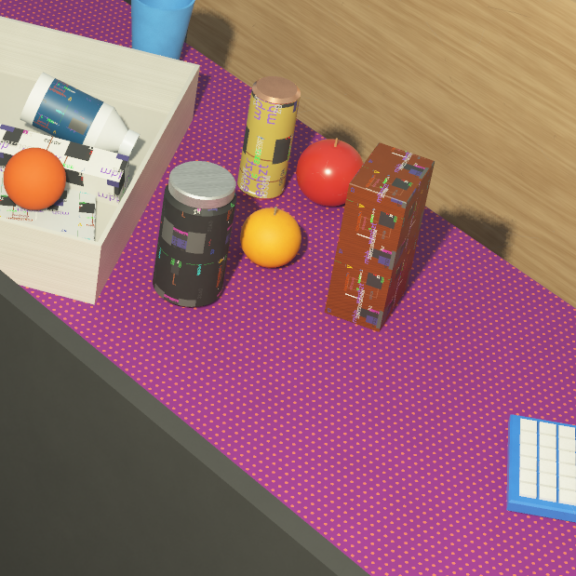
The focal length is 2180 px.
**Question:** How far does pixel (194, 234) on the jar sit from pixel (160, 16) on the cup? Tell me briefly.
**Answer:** Roughly 0.43m in a straight line.

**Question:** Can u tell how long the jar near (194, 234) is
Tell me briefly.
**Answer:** around 0.15m

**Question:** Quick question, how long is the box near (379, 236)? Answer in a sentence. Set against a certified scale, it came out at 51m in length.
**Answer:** 51m can't be right. It looks like about 0.19m.

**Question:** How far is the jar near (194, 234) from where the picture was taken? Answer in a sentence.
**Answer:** It's 2.18m away.

